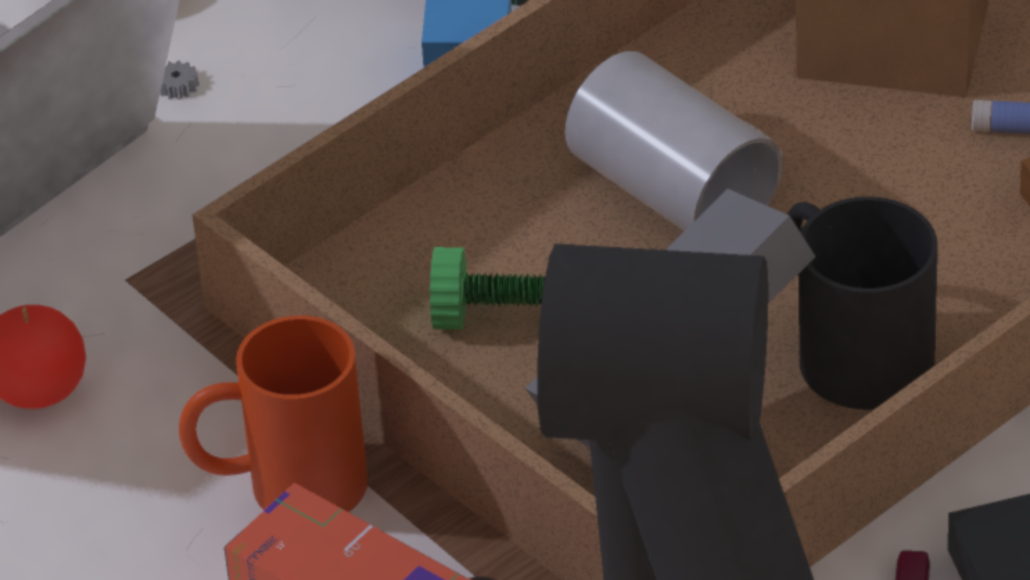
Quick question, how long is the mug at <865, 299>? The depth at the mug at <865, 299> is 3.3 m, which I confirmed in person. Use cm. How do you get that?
Depth ≈ 330.0 cm (from the question)
Edges: (860, 197), (876, 407)
Span in pixels = √((876 - 860)² + (407 - 197)²) = 211 px
Focal length ≈ 4680 px
Physical span = depth · span in pixels / focal length = 330.0 · 211 / 4680 = 14.9 cm
